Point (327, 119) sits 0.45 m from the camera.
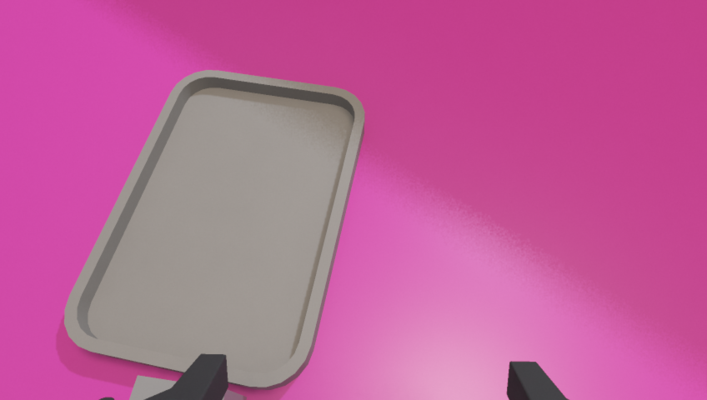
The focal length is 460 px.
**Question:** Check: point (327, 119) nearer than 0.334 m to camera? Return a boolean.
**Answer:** false

